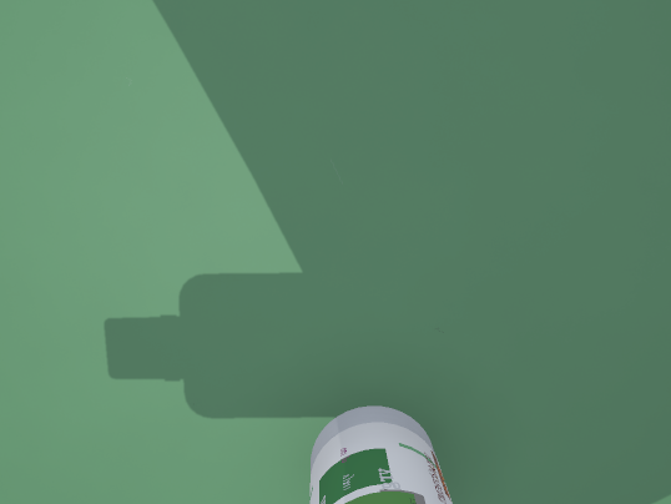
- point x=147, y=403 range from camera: 11 inches.
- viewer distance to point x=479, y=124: 10 inches.
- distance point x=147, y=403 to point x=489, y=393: 5 inches.
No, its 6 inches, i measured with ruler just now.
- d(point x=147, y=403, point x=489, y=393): 6 inches.
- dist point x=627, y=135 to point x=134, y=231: 8 inches.
